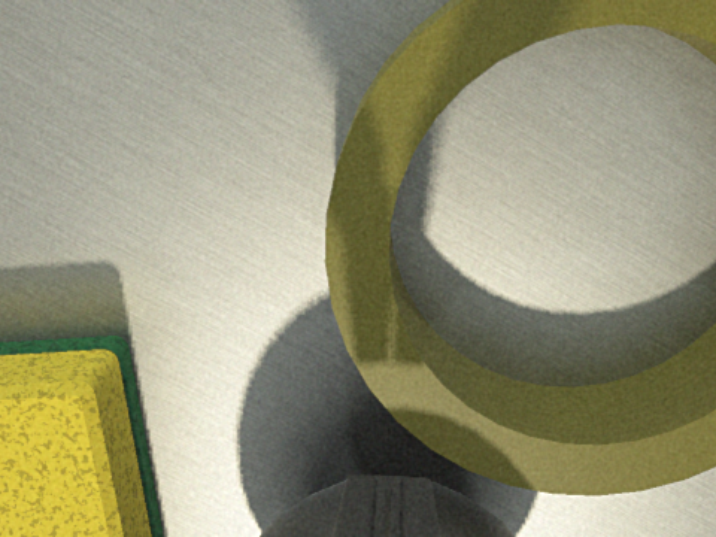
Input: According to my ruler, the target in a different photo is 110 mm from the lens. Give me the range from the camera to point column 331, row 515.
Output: Around 151 mm
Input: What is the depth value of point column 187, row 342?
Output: Around 179 mm
